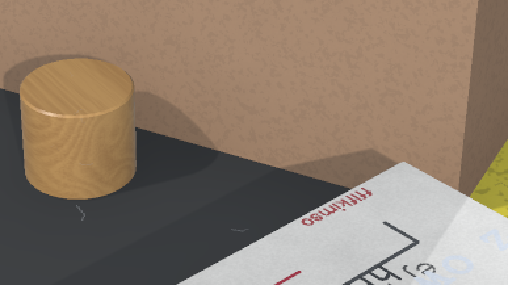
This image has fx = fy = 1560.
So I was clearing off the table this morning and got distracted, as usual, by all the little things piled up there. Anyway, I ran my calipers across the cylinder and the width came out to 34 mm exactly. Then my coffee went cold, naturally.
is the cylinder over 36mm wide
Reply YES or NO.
NO
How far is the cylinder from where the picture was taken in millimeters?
467mm from the camera.
